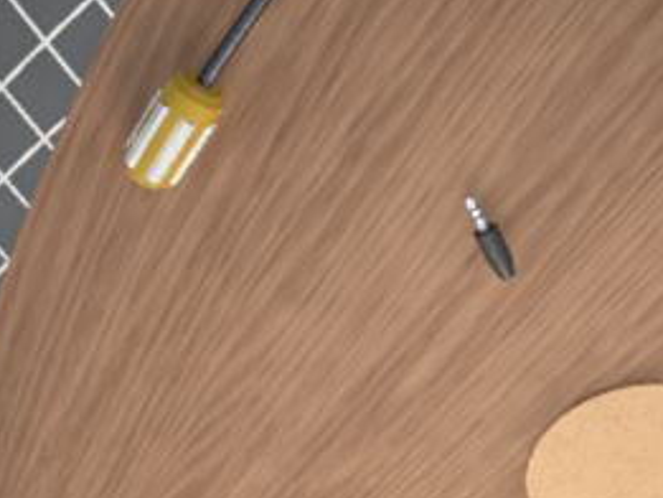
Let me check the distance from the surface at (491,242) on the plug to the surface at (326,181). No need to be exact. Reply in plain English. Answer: A straight line from the surface at (491,242) on the plug to the surface at (326,181) would be 6 cm long.
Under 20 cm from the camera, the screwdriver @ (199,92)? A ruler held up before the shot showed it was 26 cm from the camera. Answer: Nope.
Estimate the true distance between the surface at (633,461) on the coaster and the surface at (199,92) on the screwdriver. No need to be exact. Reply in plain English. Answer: From the surface at (633,461) on the coaster to the surface at (199,92) on the screwdriver it is 24 cm.
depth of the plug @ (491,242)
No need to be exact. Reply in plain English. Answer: The z-distance from the camera to the plug @ (491,242) is 28 cm.
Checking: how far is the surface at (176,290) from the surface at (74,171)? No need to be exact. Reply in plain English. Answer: Measured point to point, the surface at (176,290) and the surface at (74,171) are 6 cm apart.
